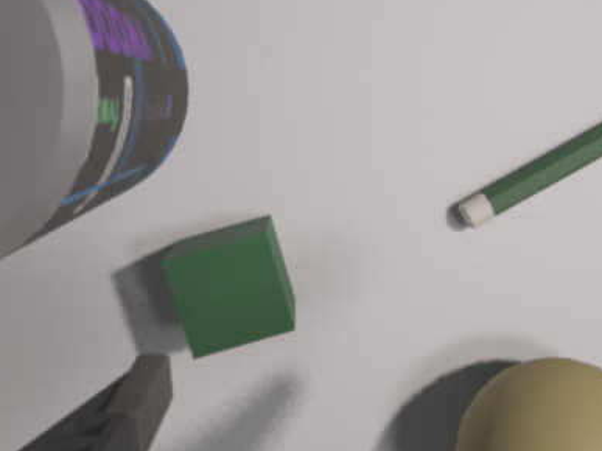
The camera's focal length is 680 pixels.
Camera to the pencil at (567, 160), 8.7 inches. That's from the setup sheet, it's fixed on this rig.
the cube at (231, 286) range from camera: 8.1 inches
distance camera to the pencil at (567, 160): 8.7 inches
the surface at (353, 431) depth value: 9.8 inches
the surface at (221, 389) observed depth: 9.7 inches
